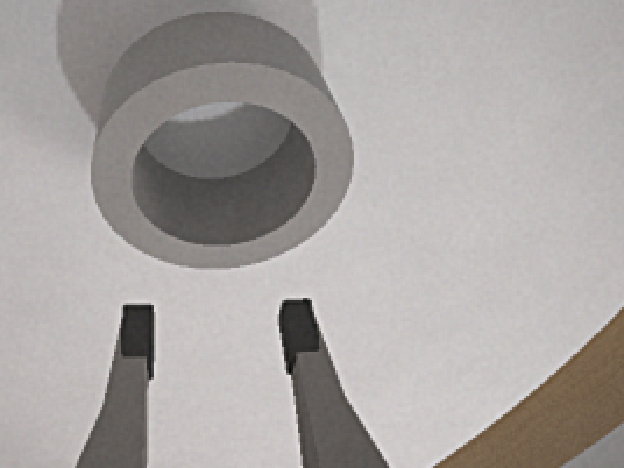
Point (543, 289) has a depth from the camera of 17.3in.
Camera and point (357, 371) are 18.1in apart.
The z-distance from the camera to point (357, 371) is 18.1in.
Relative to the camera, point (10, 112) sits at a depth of 8.6in.
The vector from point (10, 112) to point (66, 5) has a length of 2.5in.
